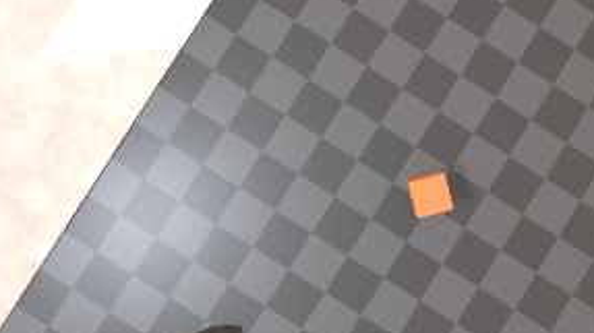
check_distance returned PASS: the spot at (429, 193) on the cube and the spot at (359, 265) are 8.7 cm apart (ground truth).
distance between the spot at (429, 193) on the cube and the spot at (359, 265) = 8.7 cm
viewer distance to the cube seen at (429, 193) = 50 cm
